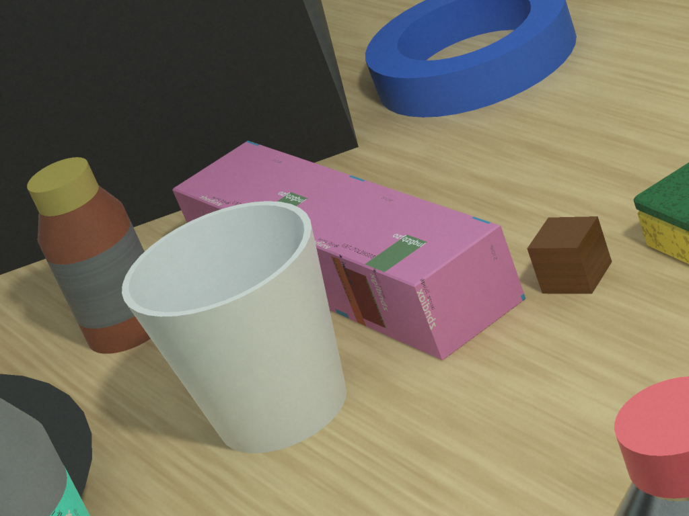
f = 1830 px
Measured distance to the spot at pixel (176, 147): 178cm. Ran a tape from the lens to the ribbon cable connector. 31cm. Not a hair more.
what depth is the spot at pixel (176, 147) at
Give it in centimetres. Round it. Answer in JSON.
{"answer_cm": 178}
